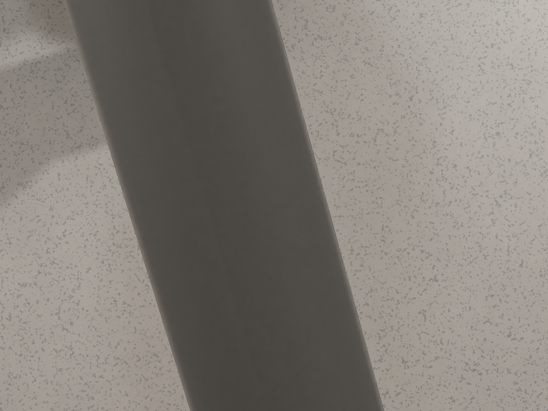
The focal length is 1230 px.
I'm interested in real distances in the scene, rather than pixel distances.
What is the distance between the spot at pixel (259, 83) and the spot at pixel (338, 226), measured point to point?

approx. 55.9 centimetres

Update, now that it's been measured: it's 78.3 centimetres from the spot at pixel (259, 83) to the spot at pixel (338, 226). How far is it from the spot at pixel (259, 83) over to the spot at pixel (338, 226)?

78.3 centimetres

